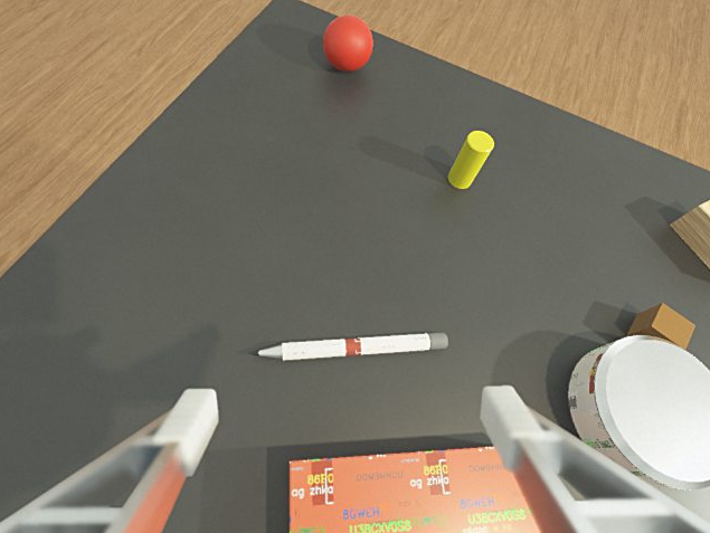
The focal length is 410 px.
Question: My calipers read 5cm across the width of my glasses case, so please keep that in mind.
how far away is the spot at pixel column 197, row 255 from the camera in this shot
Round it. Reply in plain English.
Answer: The range from the camera to the spot at pixel column 197, row 255 is 28cm.

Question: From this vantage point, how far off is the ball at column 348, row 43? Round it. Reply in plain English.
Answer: The distance between the lens and the ball at column 348, row 43 is 34cm.

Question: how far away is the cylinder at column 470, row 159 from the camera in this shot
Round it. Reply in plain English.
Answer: Measured from the camera, the cylinder at column 470, row 159 is 30cm away.

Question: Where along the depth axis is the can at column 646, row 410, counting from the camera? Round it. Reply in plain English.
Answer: The distance from the camera to the can at column 646, row 410 is 23cm.

